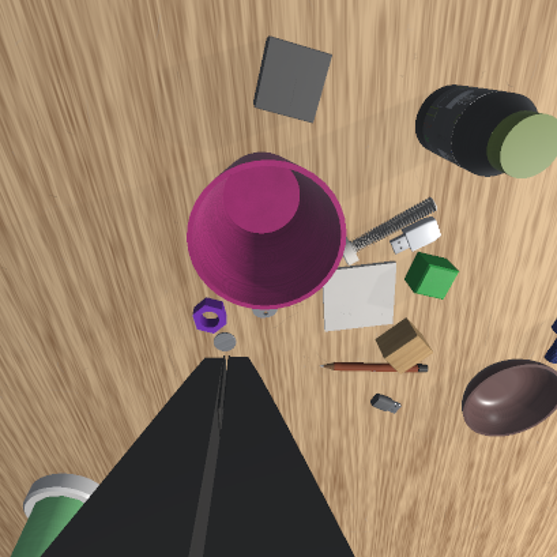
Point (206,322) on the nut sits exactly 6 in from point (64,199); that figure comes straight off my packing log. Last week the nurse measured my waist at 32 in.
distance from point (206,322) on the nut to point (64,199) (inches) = 6
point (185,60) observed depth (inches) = 11
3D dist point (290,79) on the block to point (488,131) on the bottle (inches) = 5
